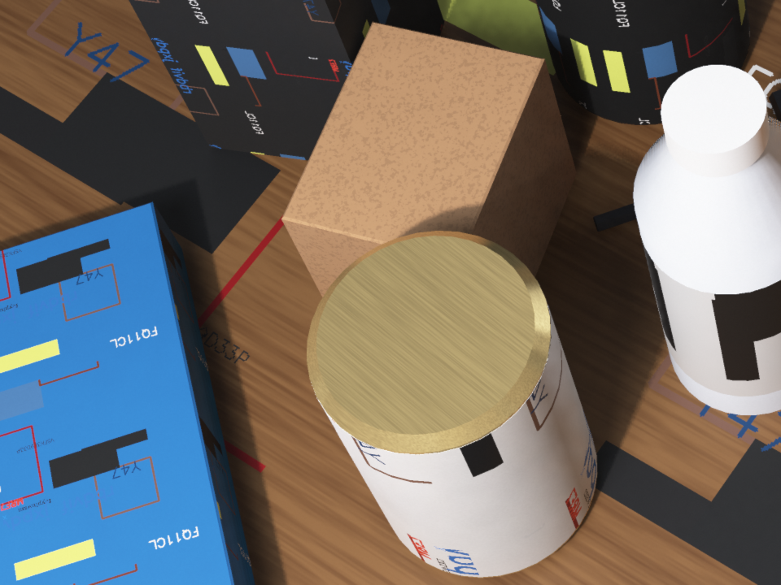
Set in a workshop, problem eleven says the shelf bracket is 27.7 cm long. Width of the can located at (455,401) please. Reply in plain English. Edge to edge, the can located at (455,401) spans 7.2 cm.
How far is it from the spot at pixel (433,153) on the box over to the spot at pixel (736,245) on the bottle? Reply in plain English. A straight line from the spot at pixel (433,153) on the box to the spot at pixel (736,245) on the bottle would be 12.2 cm long.
